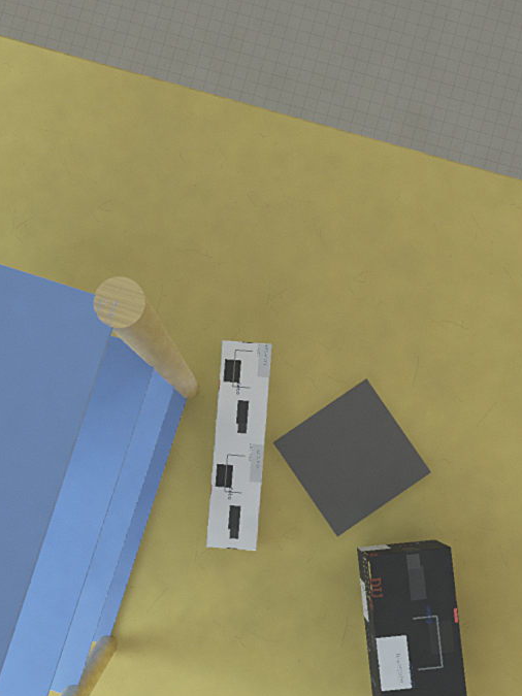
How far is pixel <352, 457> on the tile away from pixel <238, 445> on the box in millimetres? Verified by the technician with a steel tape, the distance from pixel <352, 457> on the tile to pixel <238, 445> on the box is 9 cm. 90 millimetres.
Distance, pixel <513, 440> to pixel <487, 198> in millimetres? 186 millimetres.
